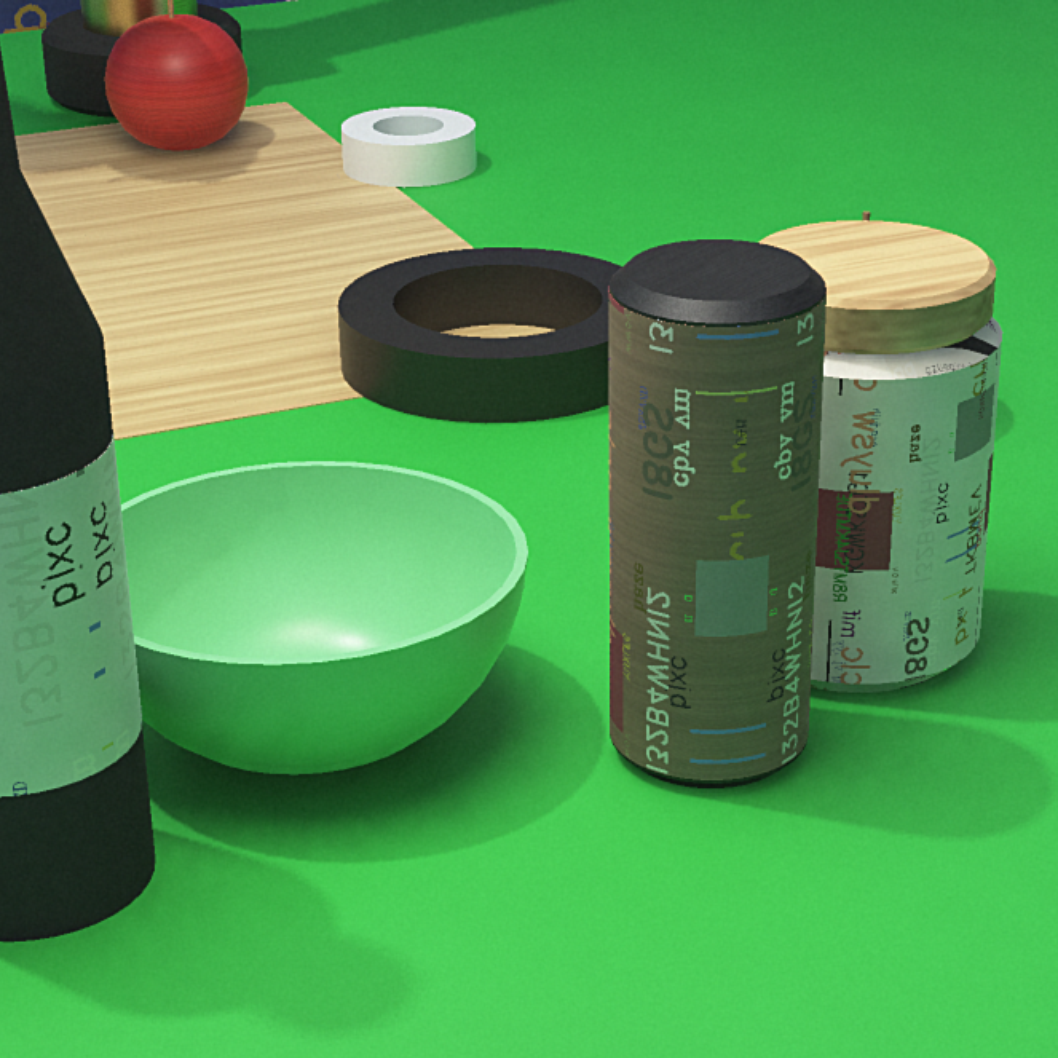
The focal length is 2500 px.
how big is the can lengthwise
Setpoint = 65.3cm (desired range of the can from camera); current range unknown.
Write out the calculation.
Depth ≈ 63.3 cm
Opposite edges: (718, 240), (718, 787)
Size in pixels = 787 - 240 = 547 px
Physical size = depth · size in pixels / focal length = 63.3 · 547 / 2500 = 13.9 cm
